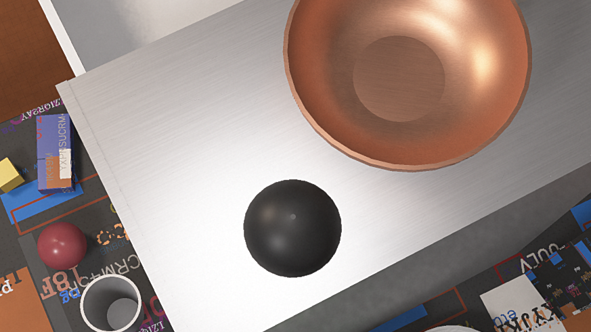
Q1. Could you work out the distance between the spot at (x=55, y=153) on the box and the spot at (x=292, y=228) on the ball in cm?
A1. 65.8 cm.

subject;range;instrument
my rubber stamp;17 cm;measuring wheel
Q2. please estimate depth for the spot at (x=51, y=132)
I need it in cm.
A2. 116.4 cm.

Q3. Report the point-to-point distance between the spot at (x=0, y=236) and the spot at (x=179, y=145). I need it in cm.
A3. 58 cm.

